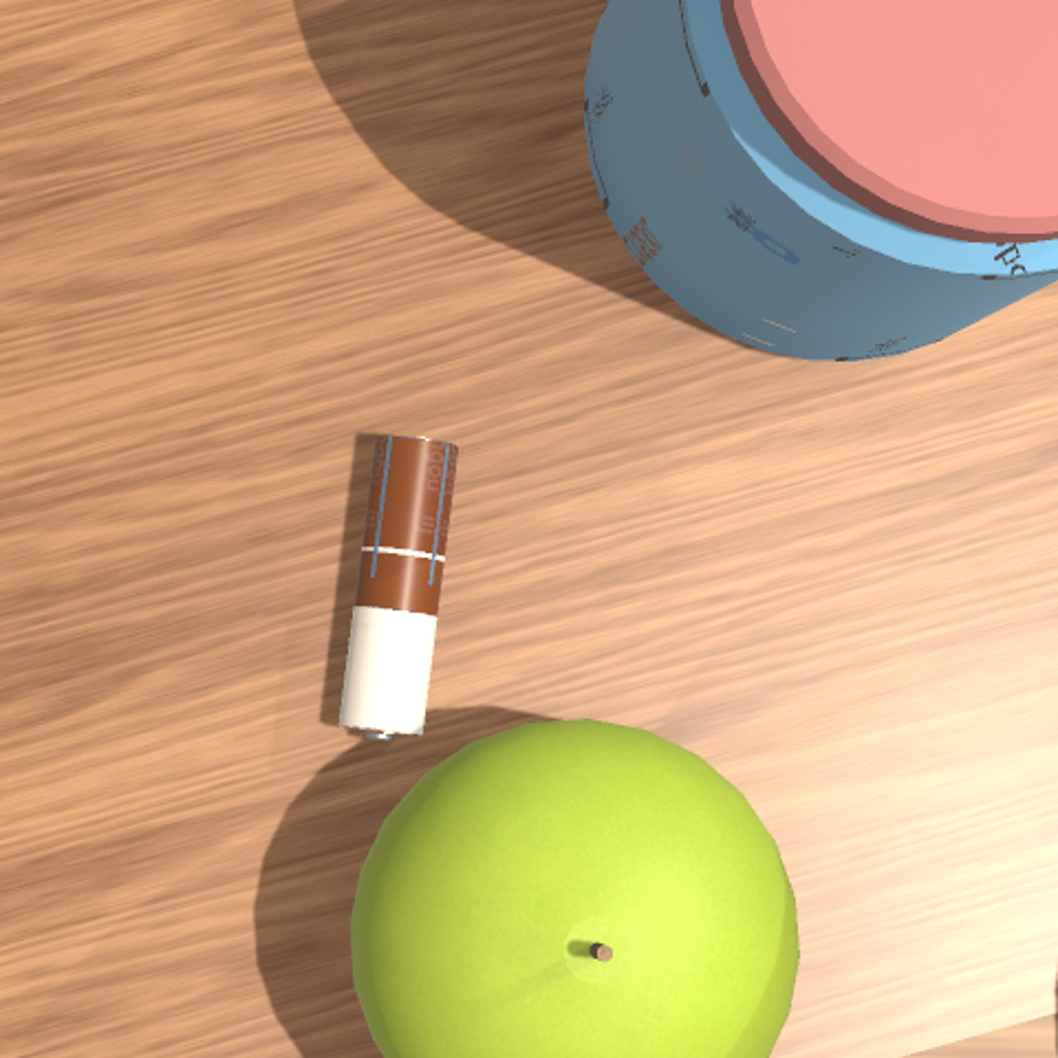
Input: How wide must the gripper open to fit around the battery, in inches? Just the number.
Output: 0.5
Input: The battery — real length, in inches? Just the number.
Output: 2
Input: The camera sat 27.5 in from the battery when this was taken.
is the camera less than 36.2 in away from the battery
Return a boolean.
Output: True
